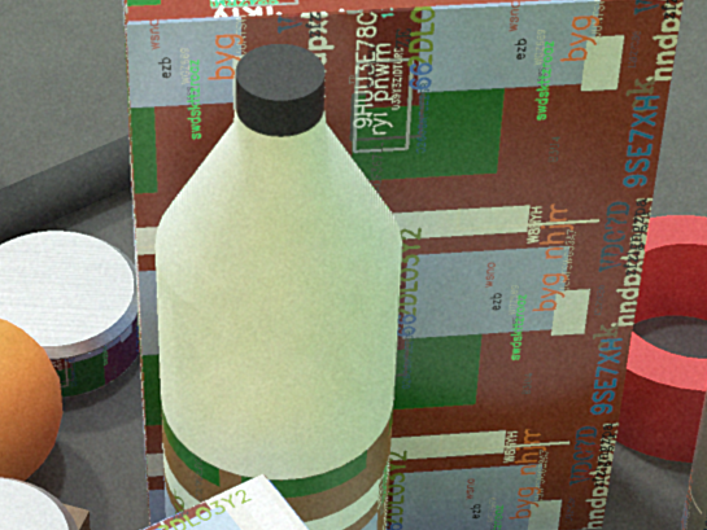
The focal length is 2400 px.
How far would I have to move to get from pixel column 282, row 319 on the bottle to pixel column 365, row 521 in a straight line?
128 mm
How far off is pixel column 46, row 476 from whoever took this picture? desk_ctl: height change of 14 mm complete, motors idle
1079 mm
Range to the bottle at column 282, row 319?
822 mm
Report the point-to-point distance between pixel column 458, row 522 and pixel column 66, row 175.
281 mm
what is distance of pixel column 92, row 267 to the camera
1127 mm
